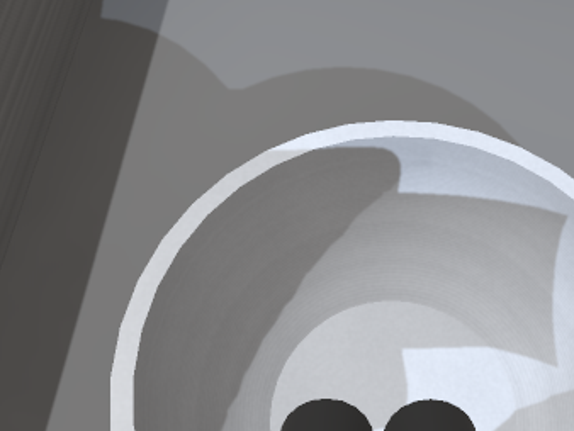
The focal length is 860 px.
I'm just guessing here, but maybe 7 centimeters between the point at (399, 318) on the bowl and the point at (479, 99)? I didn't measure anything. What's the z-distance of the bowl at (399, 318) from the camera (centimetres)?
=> 15.2
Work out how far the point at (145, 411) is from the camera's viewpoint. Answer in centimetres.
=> 12.2
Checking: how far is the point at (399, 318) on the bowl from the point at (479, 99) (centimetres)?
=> 5.4
